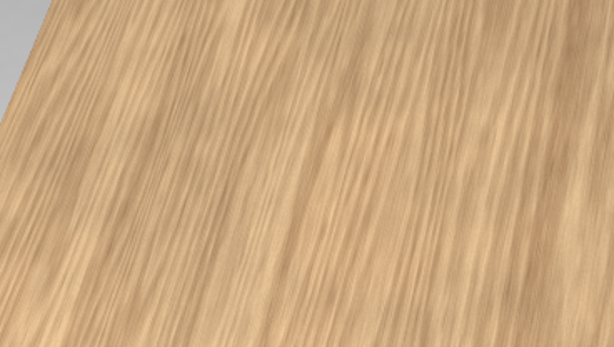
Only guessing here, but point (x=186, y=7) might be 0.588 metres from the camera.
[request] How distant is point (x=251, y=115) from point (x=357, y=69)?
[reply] ~0.042 metres
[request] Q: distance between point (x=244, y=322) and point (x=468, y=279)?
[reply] ~0.074 metres
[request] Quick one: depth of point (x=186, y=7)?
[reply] ~0.326 metres
